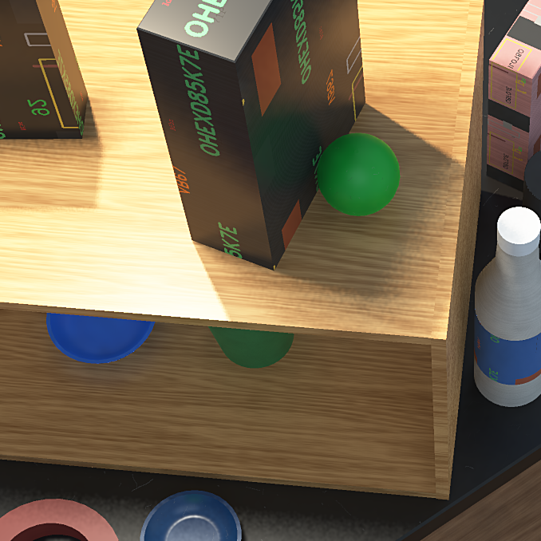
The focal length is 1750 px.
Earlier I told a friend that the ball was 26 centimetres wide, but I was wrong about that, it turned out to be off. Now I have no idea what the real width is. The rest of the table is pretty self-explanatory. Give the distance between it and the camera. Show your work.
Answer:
Real size ≈ 5.4 cm
Edges: (317, 174), (399, 174)
Size in pixels = 399 - 317 = 82 px
Distance = focal length × real size / size in pixels = 1750 × 5.4 / 82 = 115.2 cm
